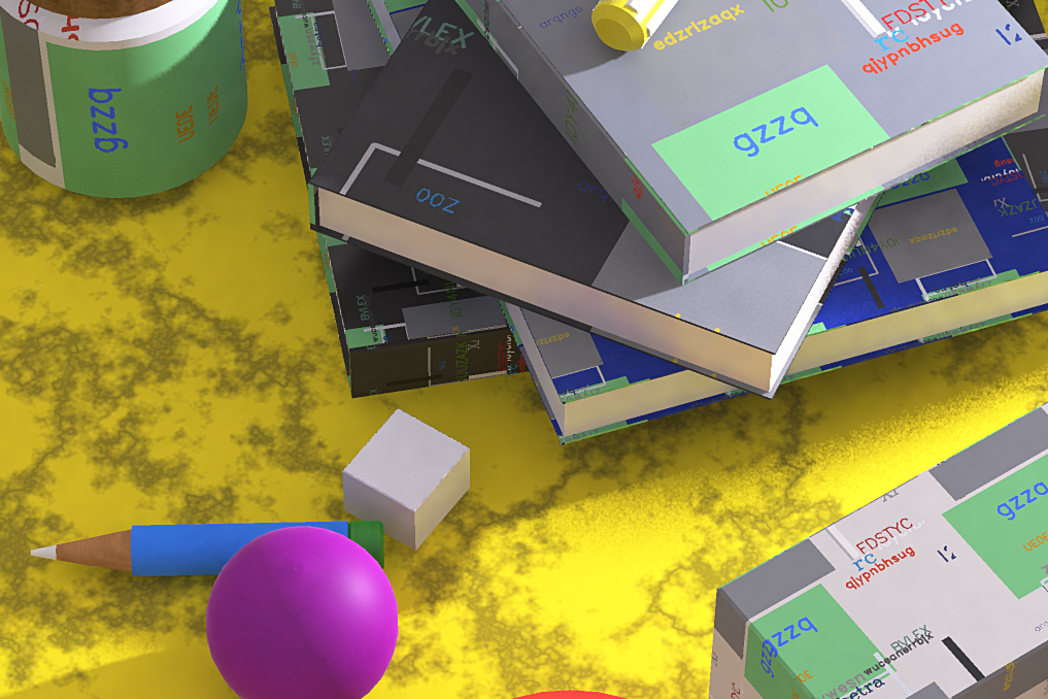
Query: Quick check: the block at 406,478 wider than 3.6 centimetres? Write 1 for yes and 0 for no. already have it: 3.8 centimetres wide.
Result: 1
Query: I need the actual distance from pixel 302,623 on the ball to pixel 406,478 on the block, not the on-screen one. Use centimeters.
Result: 9.6
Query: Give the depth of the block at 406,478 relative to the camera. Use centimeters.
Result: 139.1
